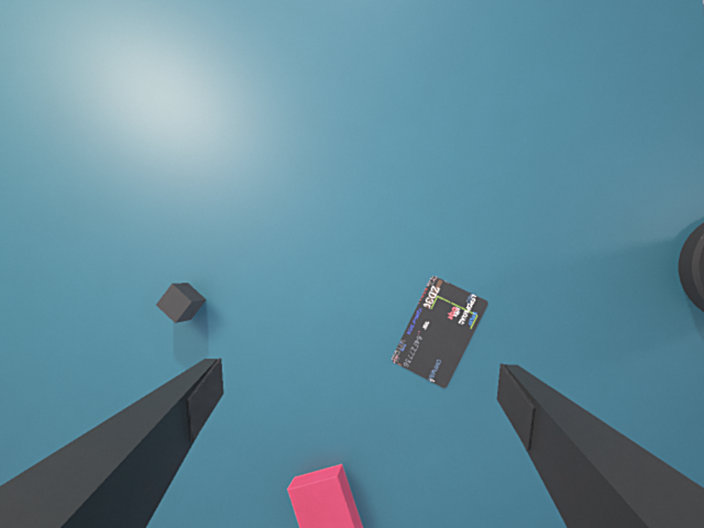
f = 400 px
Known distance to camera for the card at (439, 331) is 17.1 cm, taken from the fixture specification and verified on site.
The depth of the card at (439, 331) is 17.1 cm.
